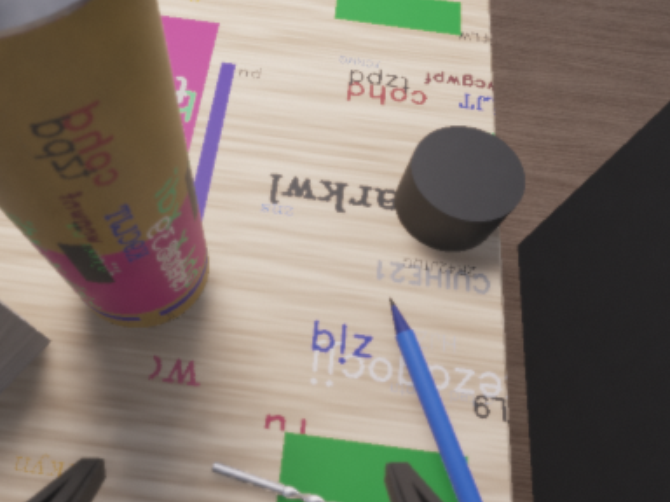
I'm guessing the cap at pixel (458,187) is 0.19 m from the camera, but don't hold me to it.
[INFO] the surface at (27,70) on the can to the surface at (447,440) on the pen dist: 0.162 m
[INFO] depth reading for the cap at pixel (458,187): 0.2 m
